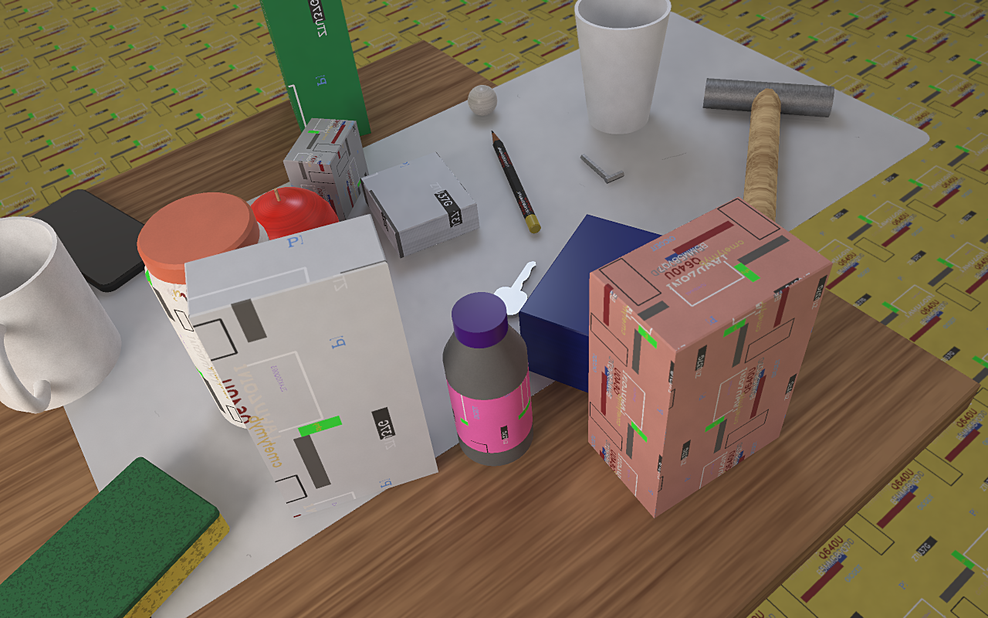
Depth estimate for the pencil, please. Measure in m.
~0.675 metres
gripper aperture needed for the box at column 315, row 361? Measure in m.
~0.09 metres
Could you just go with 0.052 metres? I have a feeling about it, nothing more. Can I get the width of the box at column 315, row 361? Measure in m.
~0.09 metres
